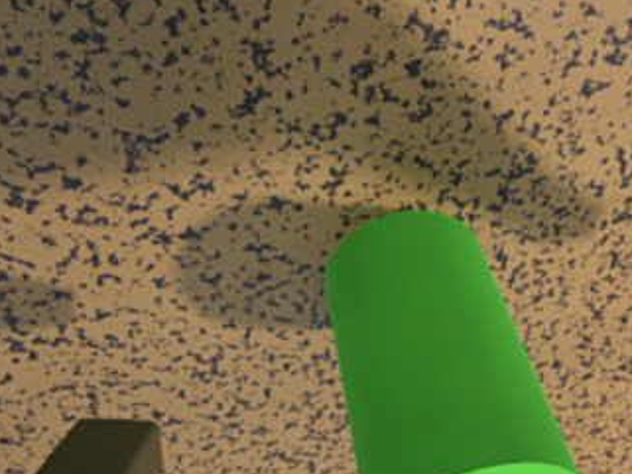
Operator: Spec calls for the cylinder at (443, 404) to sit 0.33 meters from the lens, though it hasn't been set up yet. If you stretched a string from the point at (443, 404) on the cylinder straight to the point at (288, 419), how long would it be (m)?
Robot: 0.062
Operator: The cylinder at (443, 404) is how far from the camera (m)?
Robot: 0.081
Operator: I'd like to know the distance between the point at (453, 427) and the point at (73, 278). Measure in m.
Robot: 0.06
